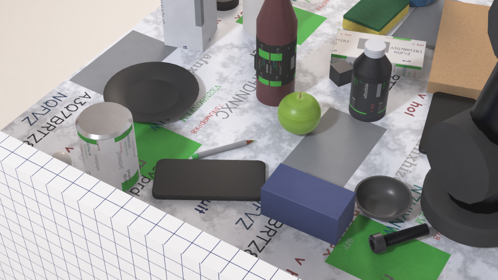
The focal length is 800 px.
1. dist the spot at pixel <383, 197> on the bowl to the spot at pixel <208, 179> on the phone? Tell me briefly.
Roughly 238 millimeters in a straight line.
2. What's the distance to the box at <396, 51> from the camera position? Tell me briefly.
1292 millimeters from the camera.
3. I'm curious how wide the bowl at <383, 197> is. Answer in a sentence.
I'd put it at 74 millimeters.
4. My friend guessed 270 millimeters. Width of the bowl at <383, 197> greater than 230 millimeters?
No.
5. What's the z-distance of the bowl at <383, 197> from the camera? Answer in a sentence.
I'd estimate 1083 millimeters.
